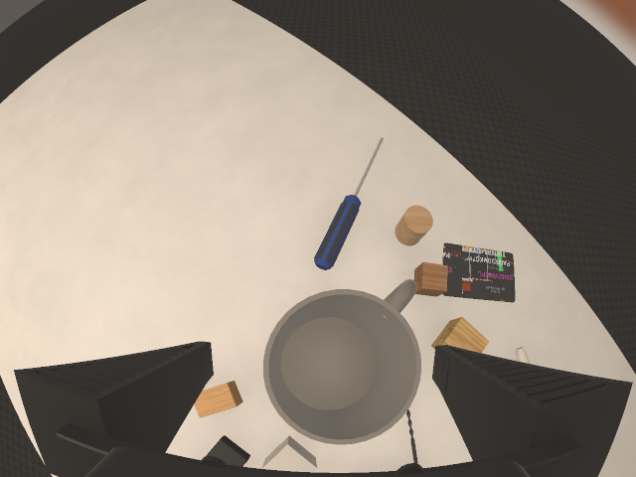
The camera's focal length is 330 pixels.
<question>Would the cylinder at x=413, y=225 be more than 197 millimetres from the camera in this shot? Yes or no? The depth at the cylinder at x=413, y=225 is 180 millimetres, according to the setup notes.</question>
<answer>No</answer>
